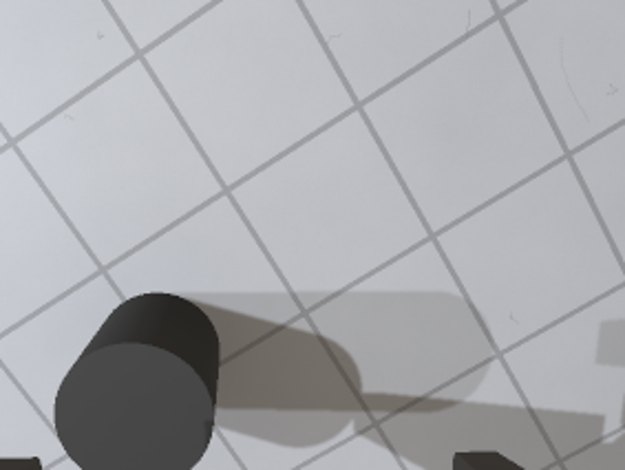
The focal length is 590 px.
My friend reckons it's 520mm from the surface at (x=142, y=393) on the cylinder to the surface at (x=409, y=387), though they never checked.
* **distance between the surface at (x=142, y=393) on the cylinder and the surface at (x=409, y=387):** 93mm
